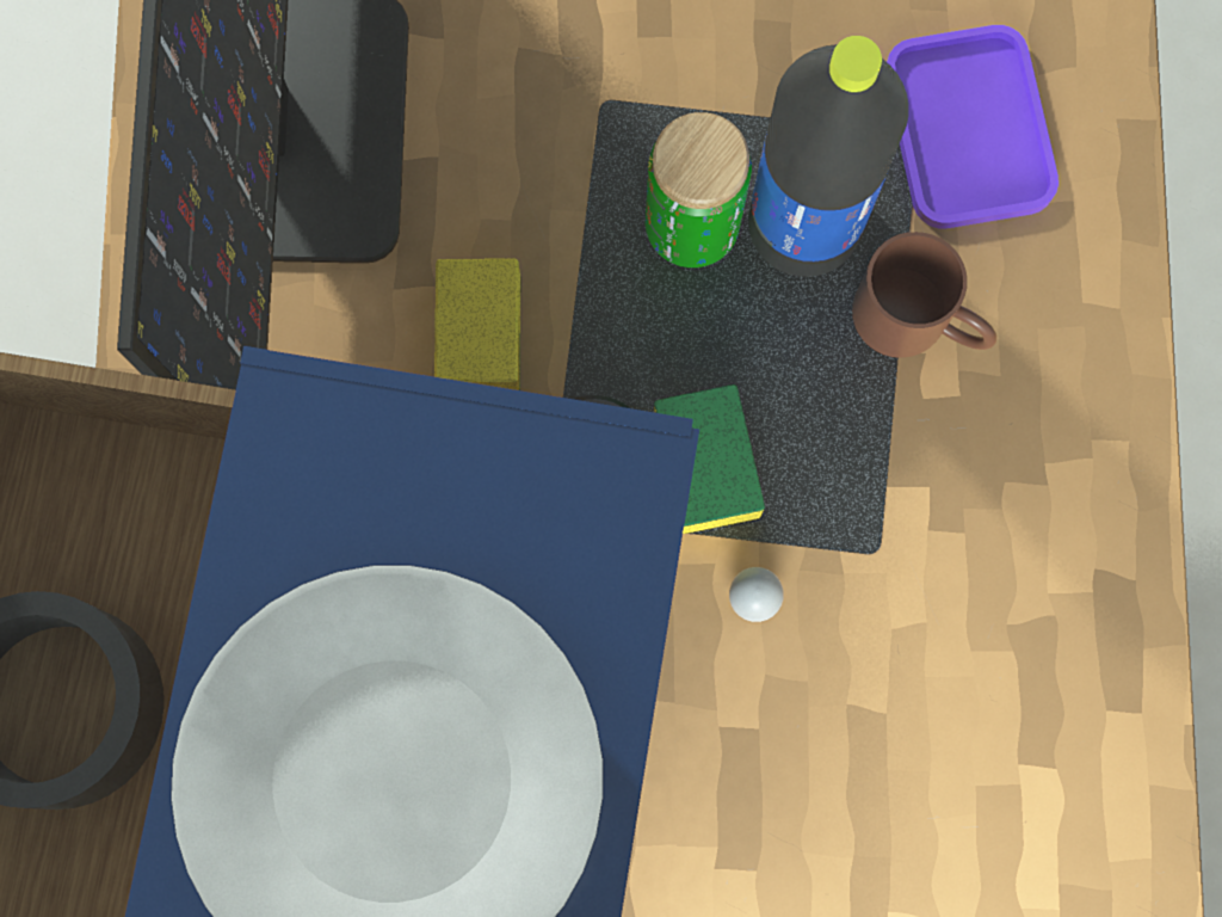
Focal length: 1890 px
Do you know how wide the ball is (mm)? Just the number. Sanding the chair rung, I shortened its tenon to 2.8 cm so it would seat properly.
39
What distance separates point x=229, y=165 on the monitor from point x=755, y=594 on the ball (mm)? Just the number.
476
